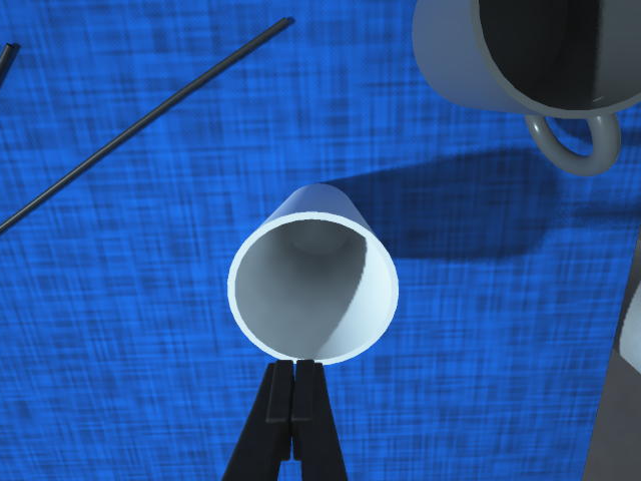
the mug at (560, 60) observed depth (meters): 0.22
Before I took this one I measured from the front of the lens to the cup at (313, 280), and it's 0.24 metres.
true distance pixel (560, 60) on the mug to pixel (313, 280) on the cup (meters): 0.18
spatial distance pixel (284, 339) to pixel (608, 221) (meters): 0.22
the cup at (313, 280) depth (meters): 0.24
